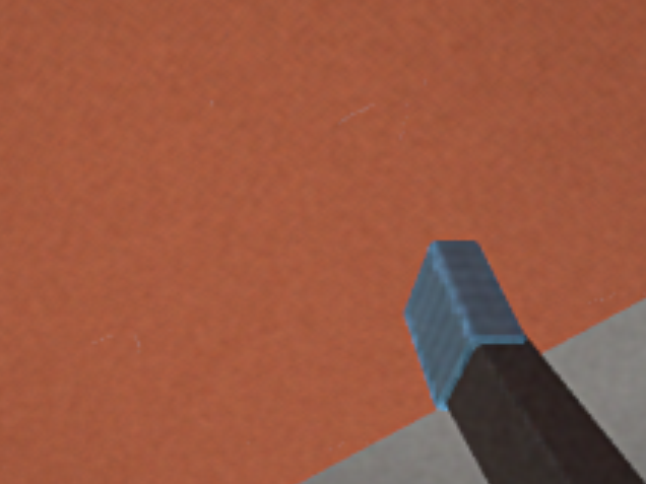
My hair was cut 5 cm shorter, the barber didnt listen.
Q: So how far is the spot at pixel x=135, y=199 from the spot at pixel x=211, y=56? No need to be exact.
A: about 10 cm
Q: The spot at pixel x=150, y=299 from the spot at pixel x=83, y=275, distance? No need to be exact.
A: about 5 cm
